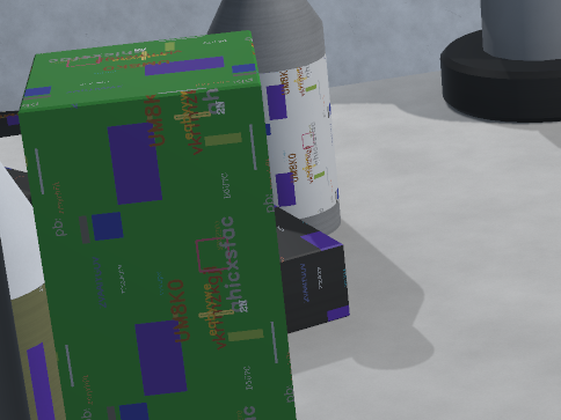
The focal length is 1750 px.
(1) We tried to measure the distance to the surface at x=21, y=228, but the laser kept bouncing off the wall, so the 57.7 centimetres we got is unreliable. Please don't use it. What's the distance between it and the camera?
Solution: Approximately 66.1 centimetres
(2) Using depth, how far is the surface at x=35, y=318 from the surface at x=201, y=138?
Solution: Approximately 15.7 centimetres
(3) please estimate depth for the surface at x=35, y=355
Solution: Approximately 67.1 centimetres
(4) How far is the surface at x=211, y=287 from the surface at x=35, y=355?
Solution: Approximately 13.6 centimetres
